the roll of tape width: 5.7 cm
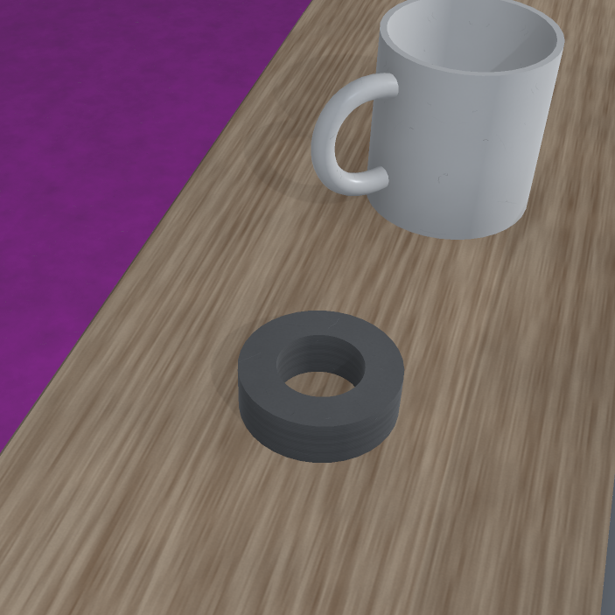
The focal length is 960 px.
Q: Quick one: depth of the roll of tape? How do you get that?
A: True size = 5.7 cm (from the question)
Endpoints: (238, 386), (401, 386)
Apparent size = 401 - 238 = 163 px
Distance = focal length * true size / apparent size = 960 * 5.7 / 163 = 33.6 cm
